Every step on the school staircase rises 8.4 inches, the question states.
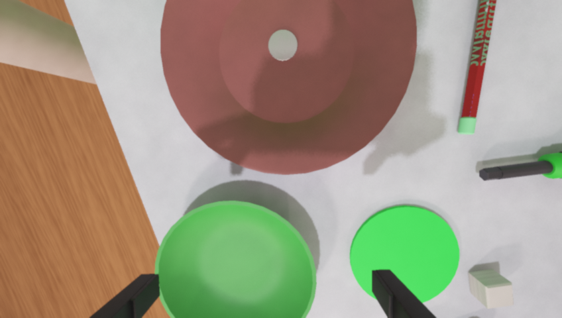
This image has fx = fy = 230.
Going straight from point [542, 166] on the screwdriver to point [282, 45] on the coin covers 8.3 inches.
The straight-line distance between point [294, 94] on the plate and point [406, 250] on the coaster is 6.2 inches.
